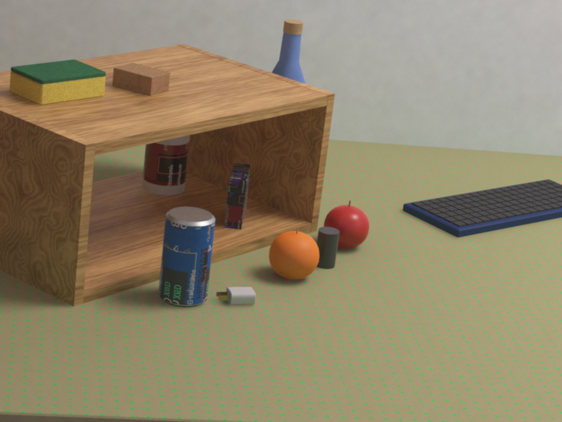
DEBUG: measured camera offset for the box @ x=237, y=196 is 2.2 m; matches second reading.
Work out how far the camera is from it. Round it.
2.2 m
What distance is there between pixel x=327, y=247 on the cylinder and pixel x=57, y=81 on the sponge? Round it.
0.4 m
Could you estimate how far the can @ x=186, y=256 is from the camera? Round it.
1.9 m
